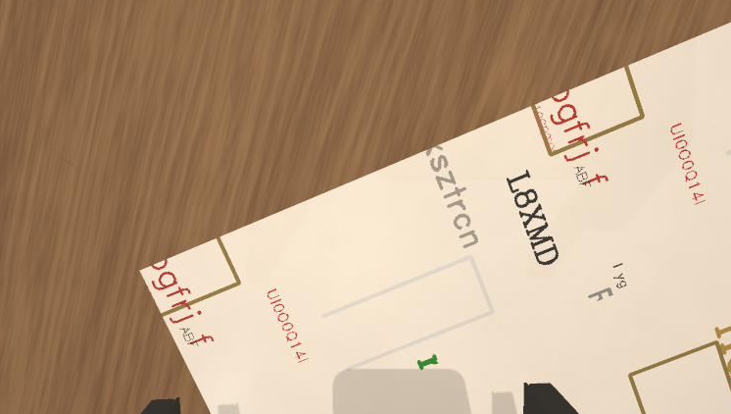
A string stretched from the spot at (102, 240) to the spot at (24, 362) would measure 61 millimeters.
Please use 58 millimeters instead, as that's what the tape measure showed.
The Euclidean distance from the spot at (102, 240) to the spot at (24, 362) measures 58 millimeters.
